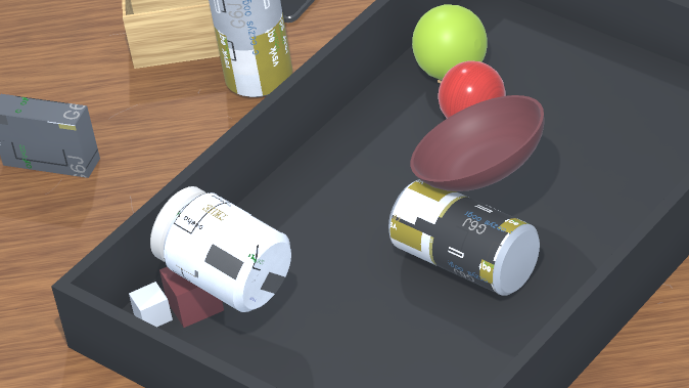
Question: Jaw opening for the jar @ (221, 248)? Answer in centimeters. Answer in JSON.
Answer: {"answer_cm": 7}

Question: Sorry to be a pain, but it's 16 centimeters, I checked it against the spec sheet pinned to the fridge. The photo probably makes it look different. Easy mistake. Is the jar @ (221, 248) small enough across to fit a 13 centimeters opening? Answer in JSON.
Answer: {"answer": false}

